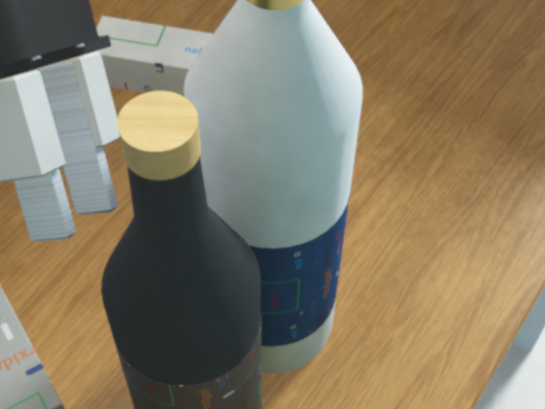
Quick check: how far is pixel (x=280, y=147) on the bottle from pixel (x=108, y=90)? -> ~89 millimetres
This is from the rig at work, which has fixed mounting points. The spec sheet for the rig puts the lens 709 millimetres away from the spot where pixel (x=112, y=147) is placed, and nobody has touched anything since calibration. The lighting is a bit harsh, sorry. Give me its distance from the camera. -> 709 millimetres
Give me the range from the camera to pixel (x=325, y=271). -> ~512 millimetres
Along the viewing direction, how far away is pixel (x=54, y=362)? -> ~598 millimetres
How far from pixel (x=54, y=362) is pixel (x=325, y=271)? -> ~210 millimetres
